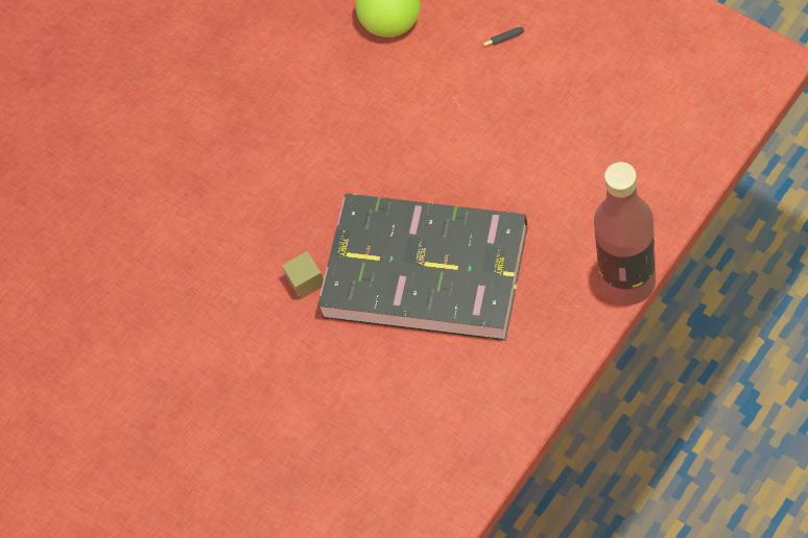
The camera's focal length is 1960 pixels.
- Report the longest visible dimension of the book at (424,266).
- Roughly 0.2 metres.
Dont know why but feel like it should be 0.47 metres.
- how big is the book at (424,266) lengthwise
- Roughly 0.2 metres.
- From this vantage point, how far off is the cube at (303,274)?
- Roughly 2.07 metres.
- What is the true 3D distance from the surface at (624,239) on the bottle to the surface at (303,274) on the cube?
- Roughly 0.36 metres.
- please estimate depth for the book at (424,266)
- Roughly 2.07 metres.
